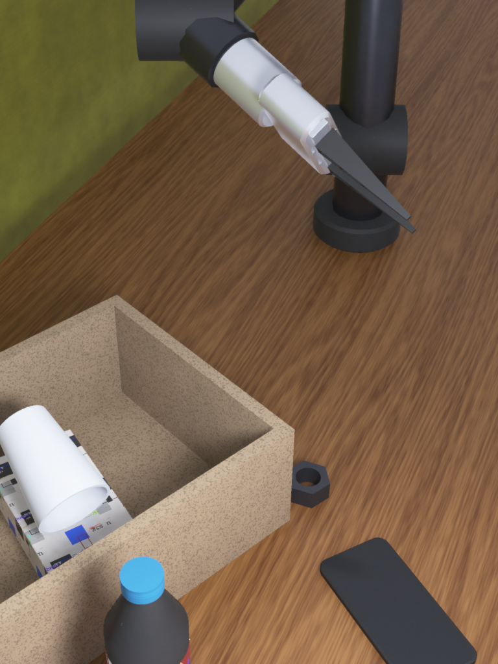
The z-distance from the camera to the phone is 91.1 centimeters.
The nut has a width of 3.6 centimeters.
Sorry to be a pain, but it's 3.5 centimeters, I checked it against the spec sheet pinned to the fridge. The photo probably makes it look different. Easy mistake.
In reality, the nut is 3.5 centimeters wide.
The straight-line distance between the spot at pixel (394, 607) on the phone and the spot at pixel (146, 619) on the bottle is 27.3 centimeters.
